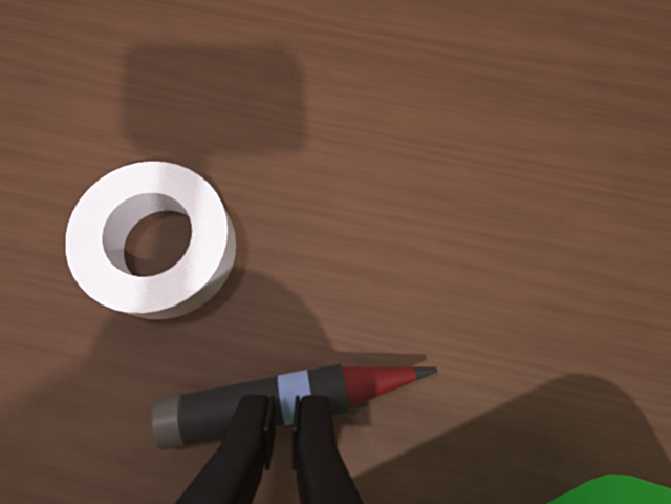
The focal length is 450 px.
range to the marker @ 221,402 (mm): 151
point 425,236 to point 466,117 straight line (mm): 60
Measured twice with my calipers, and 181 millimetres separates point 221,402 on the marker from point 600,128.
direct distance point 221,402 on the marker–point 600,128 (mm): 181
